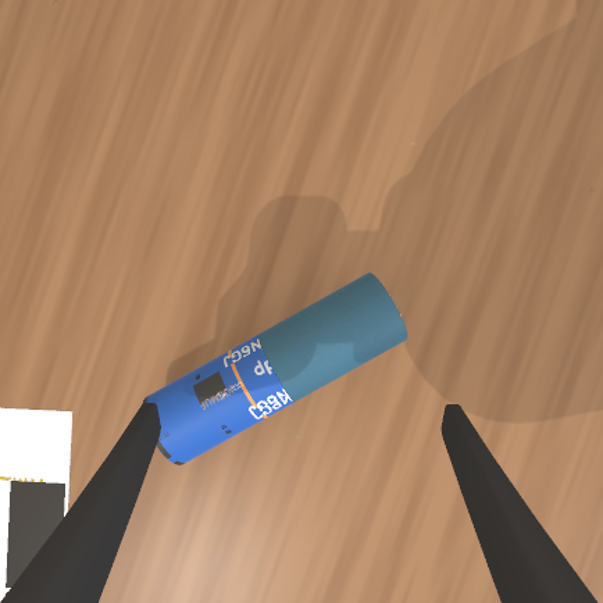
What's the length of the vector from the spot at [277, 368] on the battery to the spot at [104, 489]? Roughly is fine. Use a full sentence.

The spot at [277, 368] on the battery and the spot at [104, 489] are 5 centimeters apart.

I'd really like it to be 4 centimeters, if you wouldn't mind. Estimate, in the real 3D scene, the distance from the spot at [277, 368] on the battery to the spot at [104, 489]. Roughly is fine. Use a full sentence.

The segment joining the spot at [277, 368] on the battery and the spot at [104, 489] has a length of 5 centimeters.

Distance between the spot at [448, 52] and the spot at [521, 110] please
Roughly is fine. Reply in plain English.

Straight-line distance, the spot at [448, 52] to the spot at [521, 110]: 3 centimeters.

